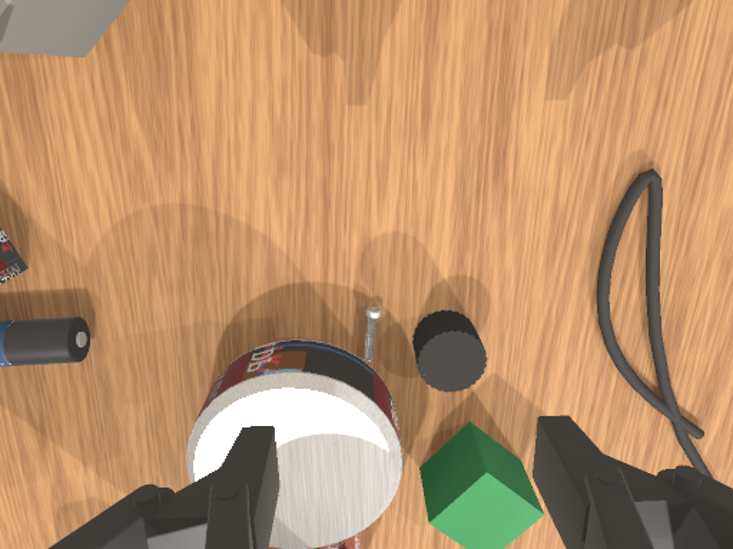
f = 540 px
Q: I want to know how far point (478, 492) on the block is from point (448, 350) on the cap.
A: 6 cm
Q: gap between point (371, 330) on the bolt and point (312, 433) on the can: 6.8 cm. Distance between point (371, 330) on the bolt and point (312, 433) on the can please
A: 6.8 cm
